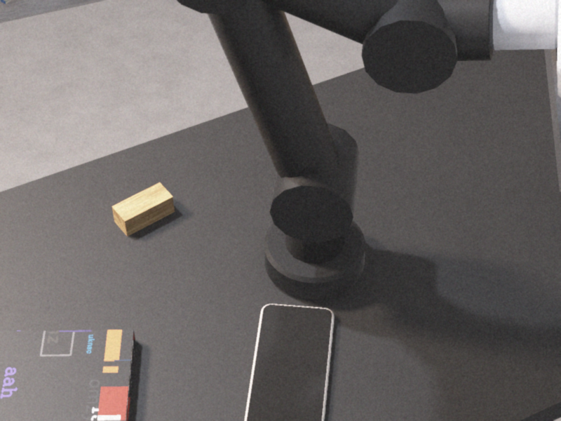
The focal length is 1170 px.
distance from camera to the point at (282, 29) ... 40 inches
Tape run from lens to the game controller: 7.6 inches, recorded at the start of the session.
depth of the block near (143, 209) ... 51 inches
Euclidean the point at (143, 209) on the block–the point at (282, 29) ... 13 inches
